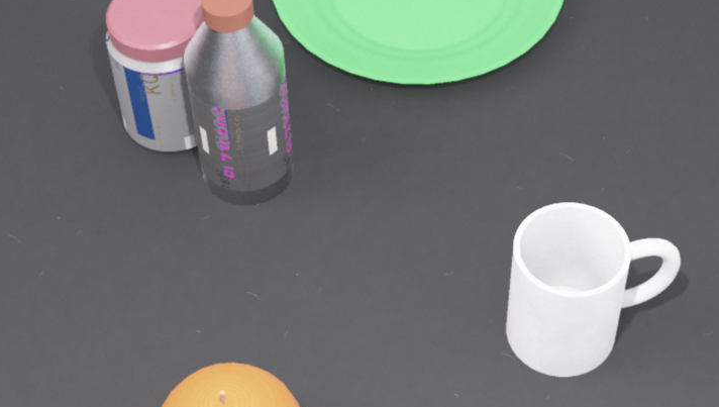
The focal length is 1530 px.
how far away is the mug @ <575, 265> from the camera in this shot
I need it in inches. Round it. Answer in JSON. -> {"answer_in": 36}
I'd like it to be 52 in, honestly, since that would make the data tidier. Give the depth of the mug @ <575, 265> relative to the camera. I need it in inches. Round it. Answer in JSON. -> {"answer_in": 36}
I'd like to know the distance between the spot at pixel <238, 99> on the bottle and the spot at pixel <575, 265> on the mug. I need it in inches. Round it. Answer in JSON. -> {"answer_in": 9}
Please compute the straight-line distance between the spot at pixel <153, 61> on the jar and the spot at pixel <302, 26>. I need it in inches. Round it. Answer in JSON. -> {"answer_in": 6}
